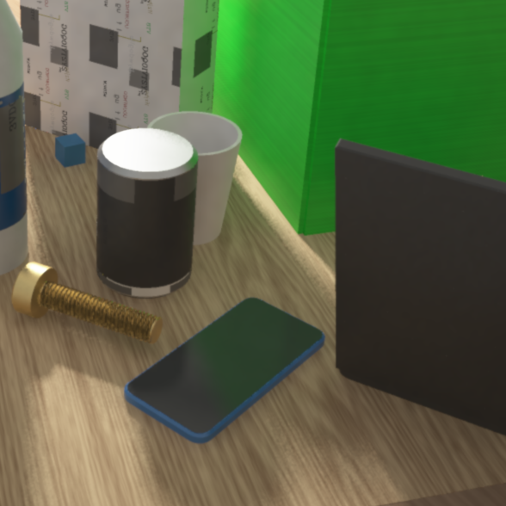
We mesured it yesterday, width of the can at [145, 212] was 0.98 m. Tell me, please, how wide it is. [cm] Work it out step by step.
0.98 m can't be right, so I'll go by the picture.
Distance ≈ 79.3 cm
Edges: (96, 212), (194, 214)
Span in pixels = √((194 - 96)² + (214 - 212)²) = 98 px
Focal length ≈ 1080 px
True span = distance × span in pixels / focal length = 79.3 × 98 / 1080 = 7.2 cm
